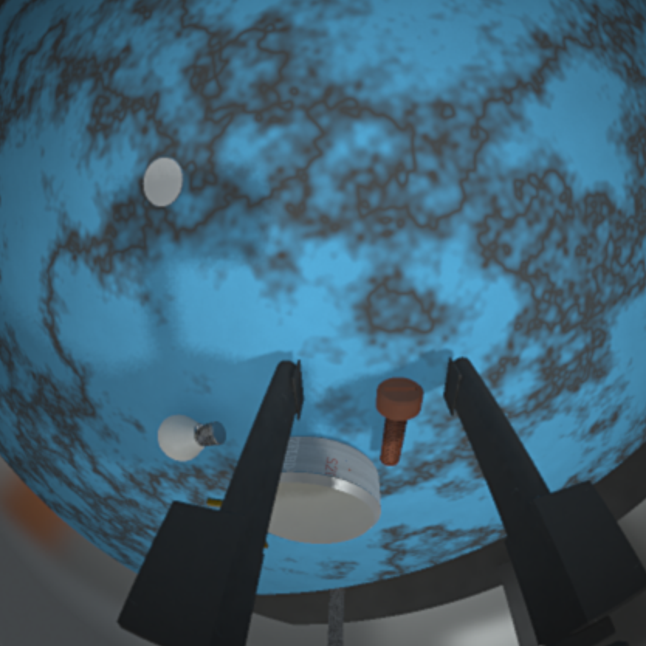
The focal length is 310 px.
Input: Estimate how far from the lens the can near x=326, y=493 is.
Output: approx. 14.4 centimetres
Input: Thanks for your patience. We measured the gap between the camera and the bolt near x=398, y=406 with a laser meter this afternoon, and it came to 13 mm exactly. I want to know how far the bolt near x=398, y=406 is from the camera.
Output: 13 mm can't be right. It looks like about 13.1 centimetres.
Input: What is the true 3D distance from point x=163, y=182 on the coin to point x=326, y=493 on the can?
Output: approx. 17.1 centimetres
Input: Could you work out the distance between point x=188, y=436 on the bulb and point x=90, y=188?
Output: approx. 14.8 centimetres
